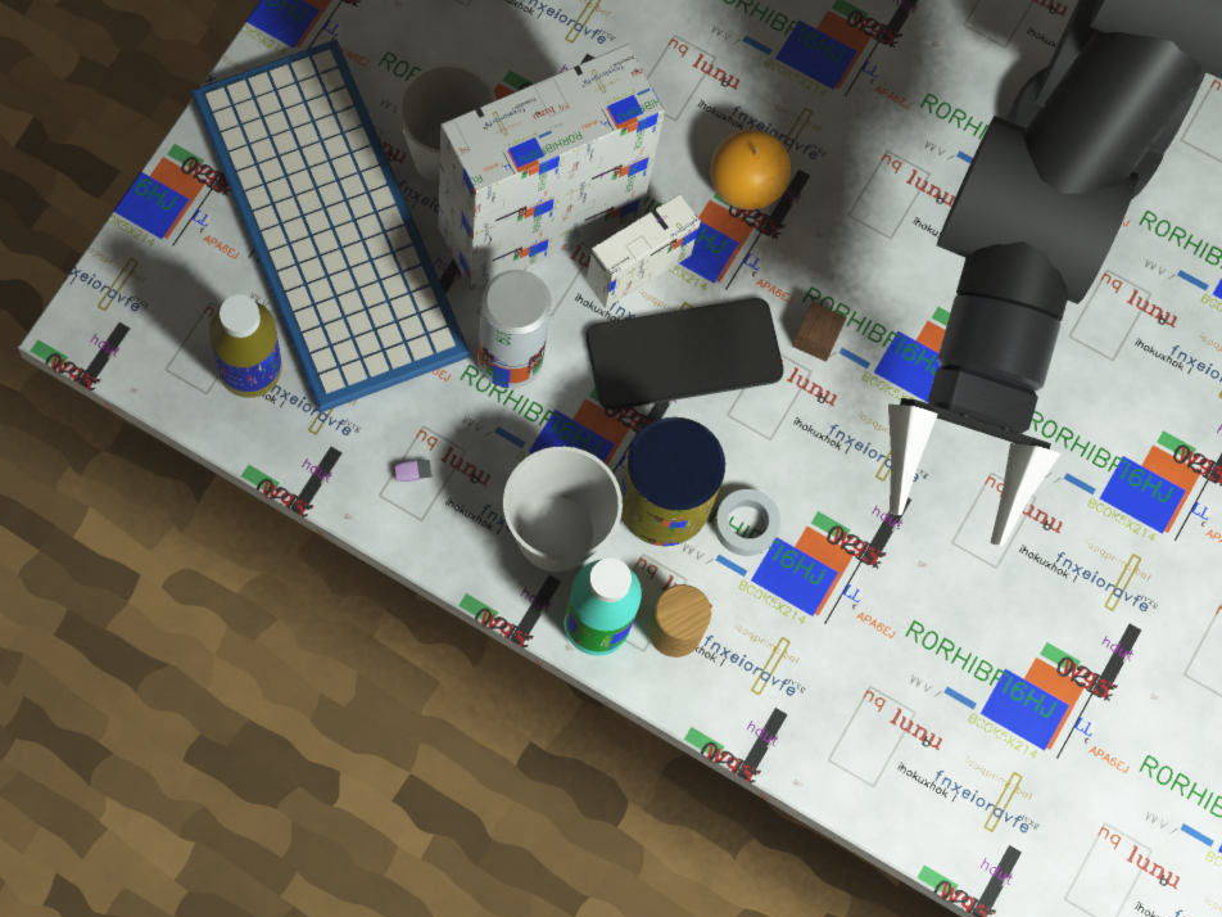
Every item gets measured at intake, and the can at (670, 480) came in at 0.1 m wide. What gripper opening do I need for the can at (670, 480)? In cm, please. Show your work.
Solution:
Actual span ≈ 10.0 cm (given)
Answer: 10.0 cm
